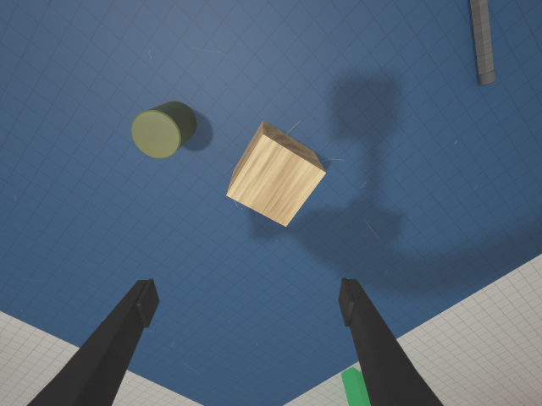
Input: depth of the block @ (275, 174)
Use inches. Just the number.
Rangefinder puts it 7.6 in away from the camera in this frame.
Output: 7.6
